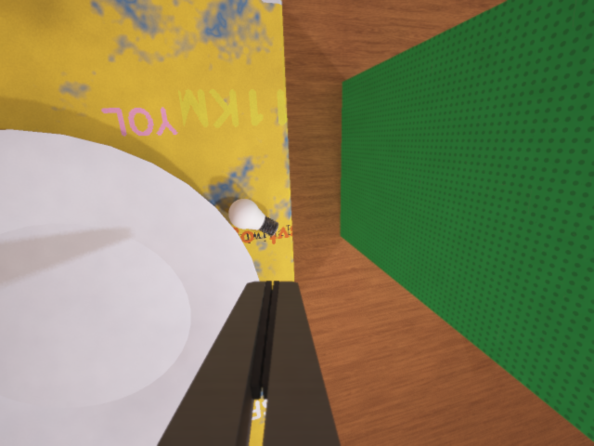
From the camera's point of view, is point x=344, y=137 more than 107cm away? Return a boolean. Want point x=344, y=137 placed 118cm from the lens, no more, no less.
false
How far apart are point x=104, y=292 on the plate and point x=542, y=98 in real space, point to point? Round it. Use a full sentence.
Between point x=104, y=292 on the plate and point x=542, y=98, the distance is 51cm.
